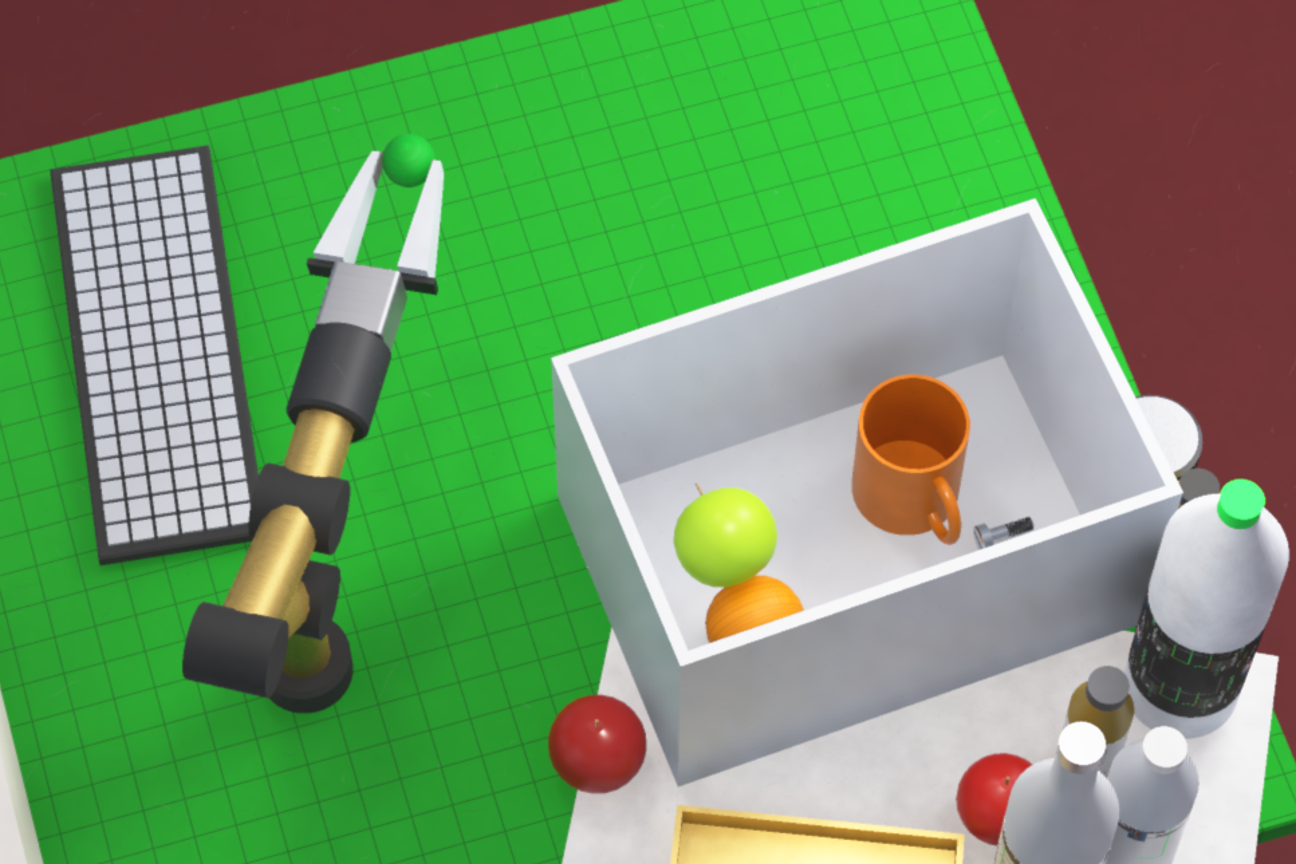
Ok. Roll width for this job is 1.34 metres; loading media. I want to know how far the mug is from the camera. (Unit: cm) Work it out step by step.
True size ≈ 8.1 cm
Endpoints: (855, 452), (963, 462)
Size in the image = √((963 - 855)² + (462 - 452)²) = 108 px
Focal length ≈ 3580 px
Distance from the camera = focal length × true size / size in the image = 3580 × 8.1 / 108 = 268.5 cm
